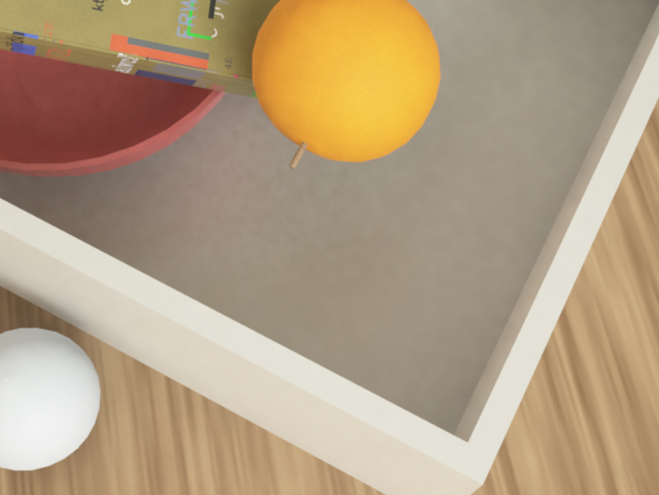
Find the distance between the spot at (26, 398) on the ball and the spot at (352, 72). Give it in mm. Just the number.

173

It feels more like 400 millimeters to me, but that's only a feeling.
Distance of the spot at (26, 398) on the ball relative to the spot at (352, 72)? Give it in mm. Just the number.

173

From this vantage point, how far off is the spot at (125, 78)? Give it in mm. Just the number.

461

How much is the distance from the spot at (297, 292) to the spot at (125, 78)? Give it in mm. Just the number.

140

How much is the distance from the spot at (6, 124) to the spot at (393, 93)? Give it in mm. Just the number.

215

